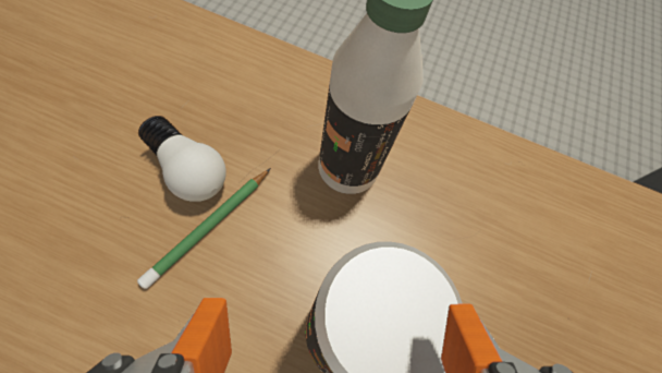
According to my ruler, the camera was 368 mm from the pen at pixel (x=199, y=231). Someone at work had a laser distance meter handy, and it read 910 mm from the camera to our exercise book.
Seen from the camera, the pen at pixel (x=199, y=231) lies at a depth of 368 mm.
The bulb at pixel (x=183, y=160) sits 347 mm from the camera.
